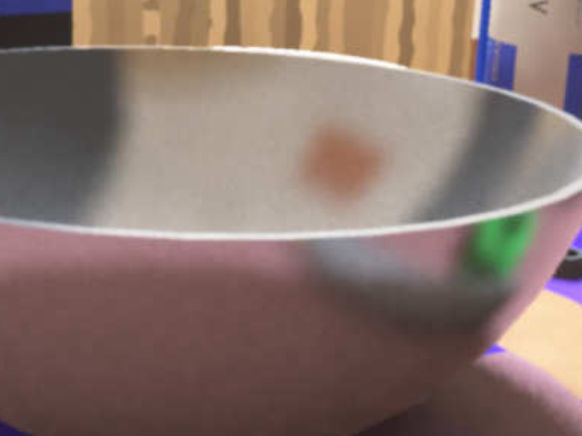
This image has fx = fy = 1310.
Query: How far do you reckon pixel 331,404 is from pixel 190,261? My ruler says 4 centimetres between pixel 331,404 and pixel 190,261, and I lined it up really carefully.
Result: The distance from pixel 331,404 to pixel 190,261 is 4 centimetres.
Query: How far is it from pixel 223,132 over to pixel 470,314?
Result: A straight line from pixel 223,132 to pixel 470,314 would be 12.7 centimetres long.
